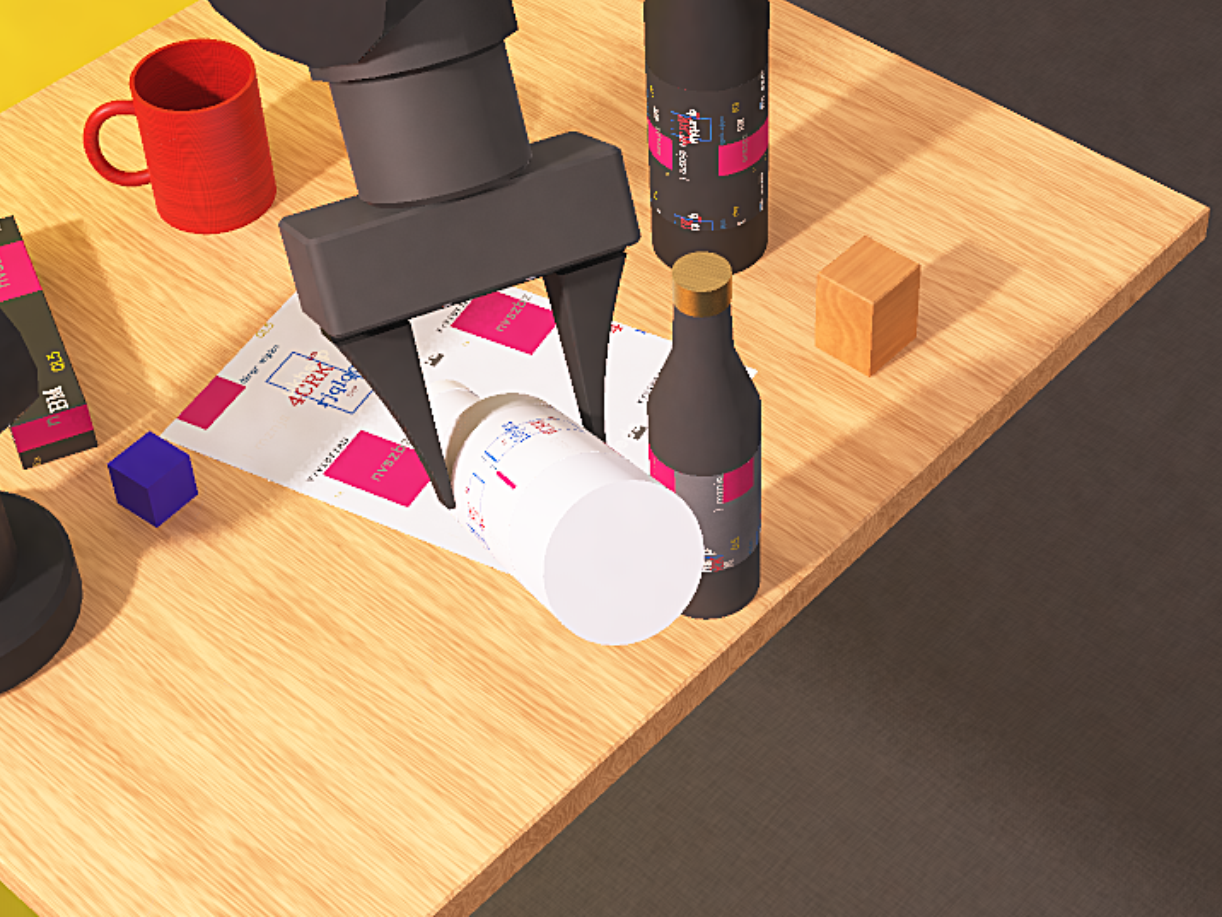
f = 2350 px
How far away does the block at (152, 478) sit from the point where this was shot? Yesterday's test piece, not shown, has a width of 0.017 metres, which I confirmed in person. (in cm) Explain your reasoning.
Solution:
Actual size ≈ 4.8 cm
Opposite edges: (121, 504), (185, 452)
Size in the image = √((185 − 121)² + (504 − 452)²) = 82 px
Depth = focal length × actual size ÷ size in the image = 2350 × 4.8 ÷ 82 = 137.6 cm
